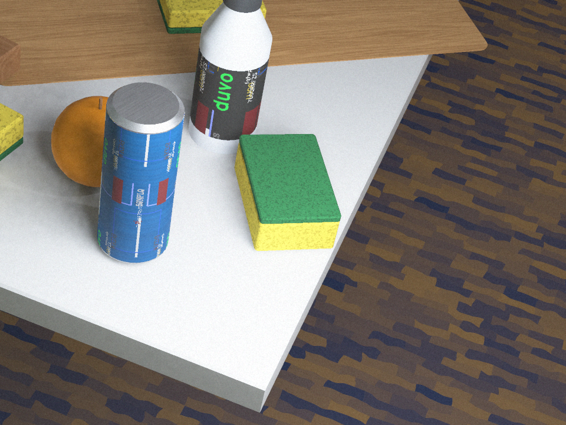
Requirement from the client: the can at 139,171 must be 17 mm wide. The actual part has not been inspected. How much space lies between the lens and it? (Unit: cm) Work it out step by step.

Real span ≈ 5.2 cm
Edge pixels: (101, 169), (176, 176)
Apparent span = √((176 − 101)² + (176 − 169)²) = 75 px
Focal length ≈ 1210 px
Depth = focal length × real span / apparent span = 1210 × 5.2 / 75 = 83.9 cm
